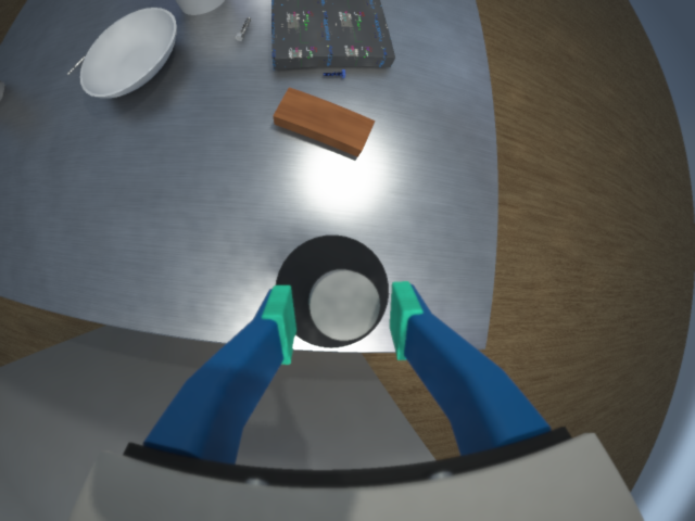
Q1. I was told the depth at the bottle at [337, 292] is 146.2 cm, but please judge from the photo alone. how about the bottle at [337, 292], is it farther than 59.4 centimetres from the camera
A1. no

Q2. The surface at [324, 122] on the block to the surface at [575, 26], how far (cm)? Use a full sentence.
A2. The 3D distance between the surface at [324, 122] on the block and the surface at [575, 26] comes to 268.8 centimetres.

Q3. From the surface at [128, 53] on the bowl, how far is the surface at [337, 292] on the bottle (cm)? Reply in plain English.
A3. Straight-line distance, the surface at [128, 53] on the bowl to the surface at [337, 292] on the bottle: 38.1 centimetres.

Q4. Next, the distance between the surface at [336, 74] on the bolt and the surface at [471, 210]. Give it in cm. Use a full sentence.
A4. The 3D distance between the surface at [336, 74] on the bolt and the surface at [471, 210] comes to 20.3 centimetres.

